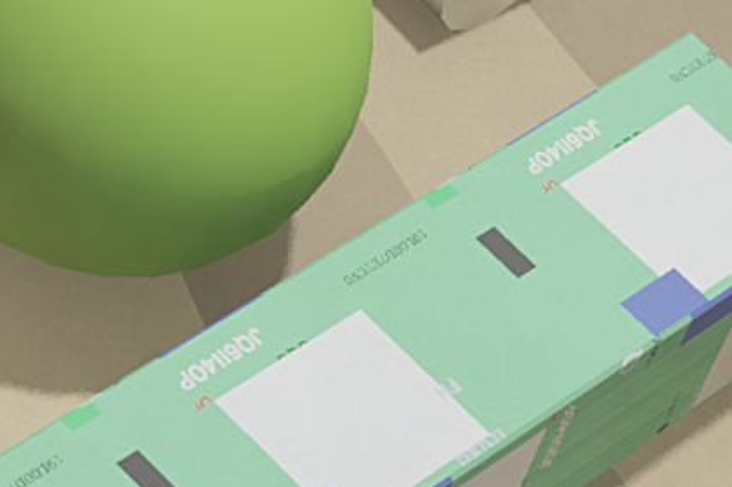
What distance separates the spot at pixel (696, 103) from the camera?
about 69 centimetres

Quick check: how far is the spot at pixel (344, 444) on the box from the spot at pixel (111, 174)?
about 5.5 centimetres

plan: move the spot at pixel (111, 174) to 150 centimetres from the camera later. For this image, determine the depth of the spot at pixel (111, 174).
about 64.1 centimetres

